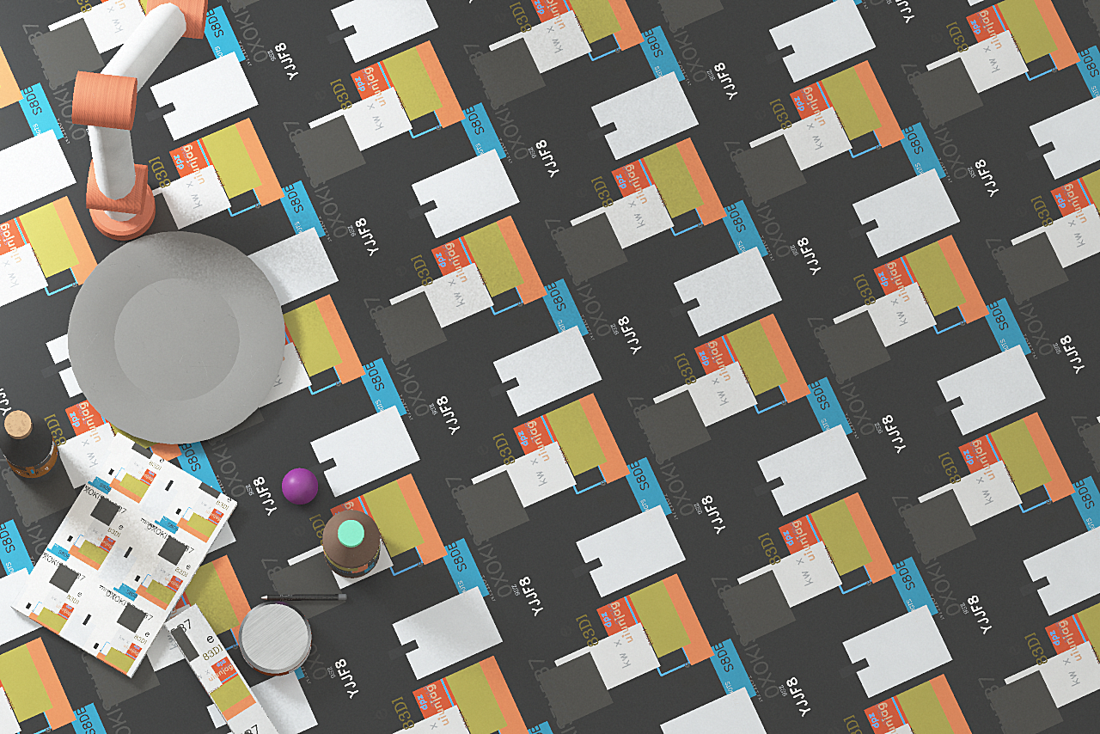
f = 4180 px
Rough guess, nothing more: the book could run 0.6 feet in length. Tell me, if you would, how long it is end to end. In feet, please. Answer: 0.8 feet
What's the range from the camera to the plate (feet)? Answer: 16.3 feet
